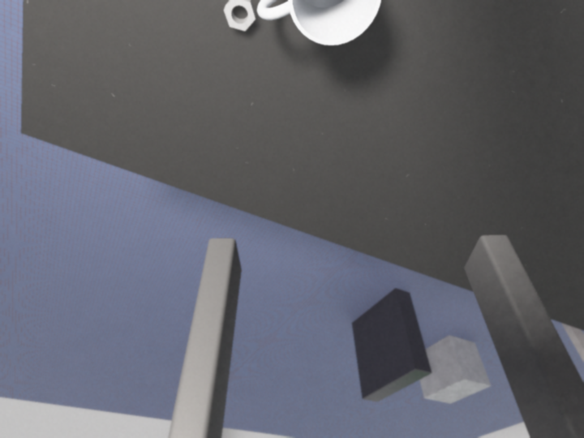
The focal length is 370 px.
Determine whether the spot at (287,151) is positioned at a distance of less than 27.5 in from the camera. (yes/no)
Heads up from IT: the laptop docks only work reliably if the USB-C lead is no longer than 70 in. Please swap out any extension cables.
yes

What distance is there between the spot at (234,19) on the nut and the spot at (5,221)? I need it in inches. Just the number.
78.9

